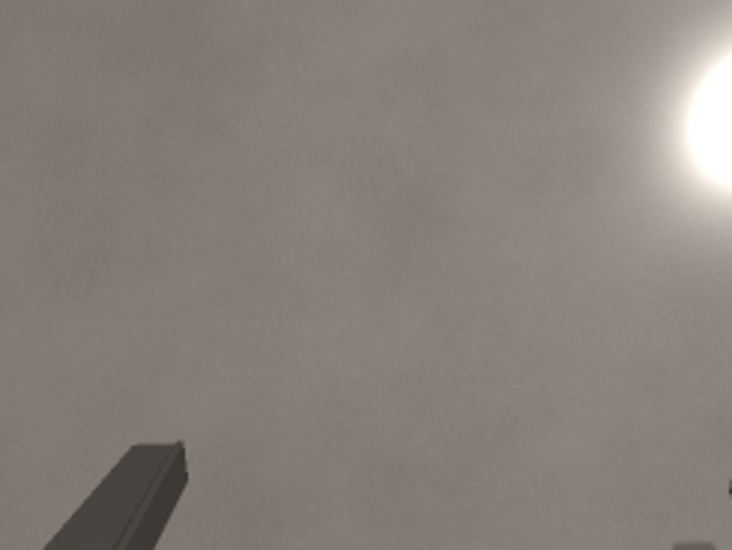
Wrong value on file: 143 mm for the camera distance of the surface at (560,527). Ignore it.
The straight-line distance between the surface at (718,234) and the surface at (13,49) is 148 mm.
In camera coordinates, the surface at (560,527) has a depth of 137 mm.
